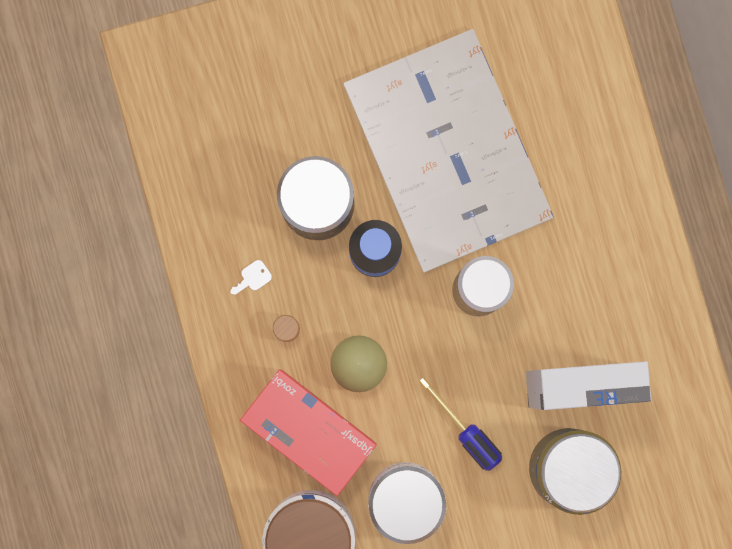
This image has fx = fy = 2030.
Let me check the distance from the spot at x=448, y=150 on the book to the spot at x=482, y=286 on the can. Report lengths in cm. 19 cm
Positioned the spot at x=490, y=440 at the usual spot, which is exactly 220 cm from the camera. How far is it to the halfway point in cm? 110 cm
